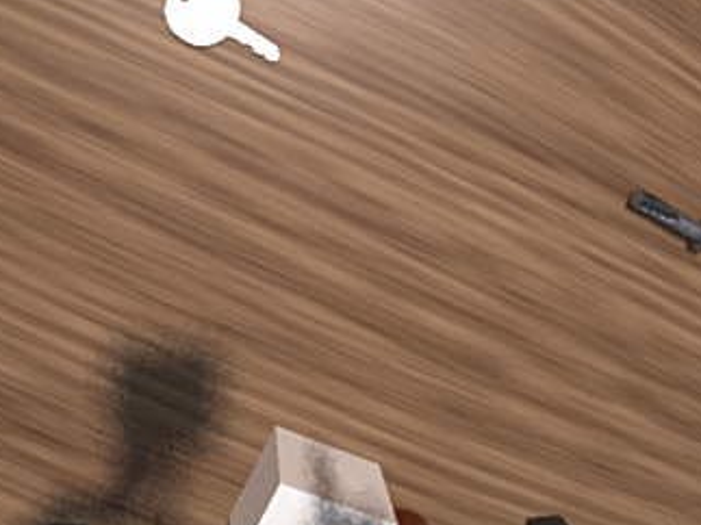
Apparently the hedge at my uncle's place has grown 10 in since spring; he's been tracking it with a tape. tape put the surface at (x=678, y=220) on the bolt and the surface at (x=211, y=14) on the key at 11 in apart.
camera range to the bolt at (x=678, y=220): 17 in
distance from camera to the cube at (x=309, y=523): 15 in
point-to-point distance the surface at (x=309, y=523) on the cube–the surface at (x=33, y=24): 11 in
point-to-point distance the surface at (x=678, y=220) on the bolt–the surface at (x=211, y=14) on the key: 11 in
